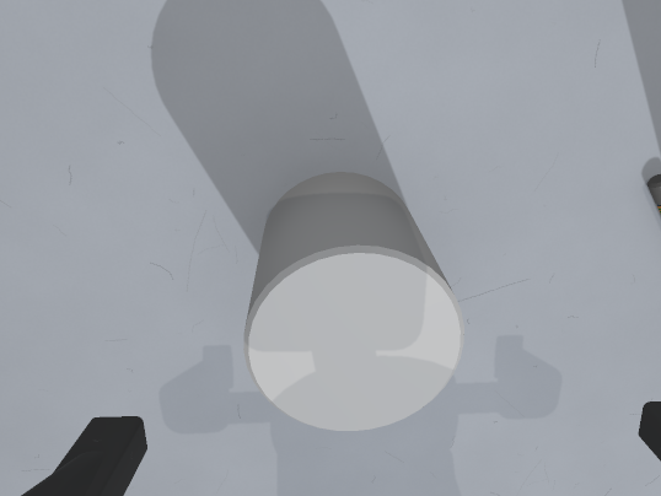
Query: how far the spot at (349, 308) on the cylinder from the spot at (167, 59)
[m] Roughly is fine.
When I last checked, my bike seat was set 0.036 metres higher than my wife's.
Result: 0.09
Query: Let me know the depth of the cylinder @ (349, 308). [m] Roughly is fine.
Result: 0.12
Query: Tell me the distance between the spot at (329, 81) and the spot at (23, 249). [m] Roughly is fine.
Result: 0.12
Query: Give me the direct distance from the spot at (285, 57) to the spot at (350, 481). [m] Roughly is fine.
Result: 0.18
